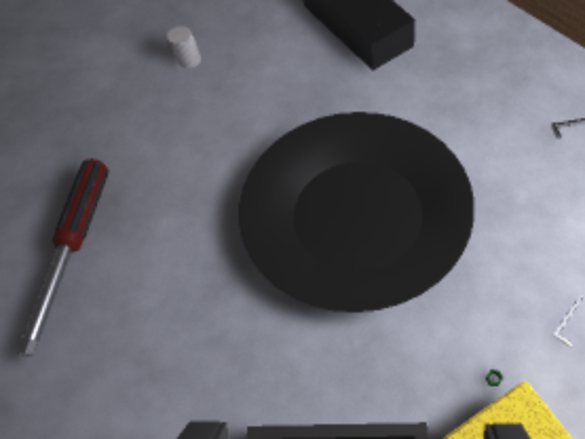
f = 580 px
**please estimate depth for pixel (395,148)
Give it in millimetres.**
About 445 mm

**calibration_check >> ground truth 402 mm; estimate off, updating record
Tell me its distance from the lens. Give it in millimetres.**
402 mm

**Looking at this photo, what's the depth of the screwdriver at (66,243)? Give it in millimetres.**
About 393 mm

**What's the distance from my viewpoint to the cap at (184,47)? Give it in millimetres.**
About 465 mm

